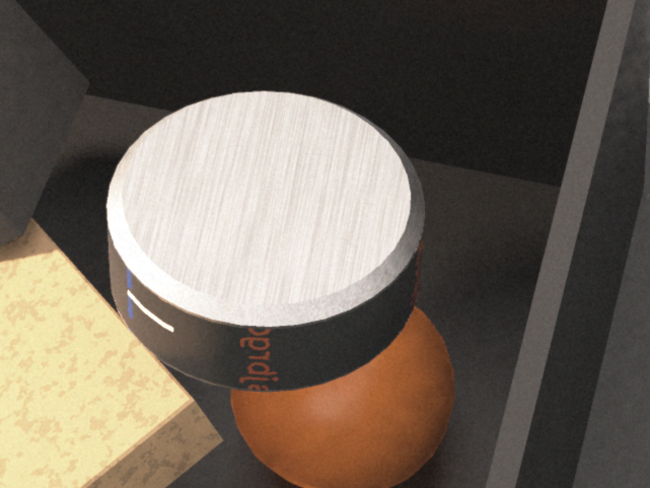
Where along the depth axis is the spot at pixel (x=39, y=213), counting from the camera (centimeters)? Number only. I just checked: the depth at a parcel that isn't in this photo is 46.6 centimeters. 95.2
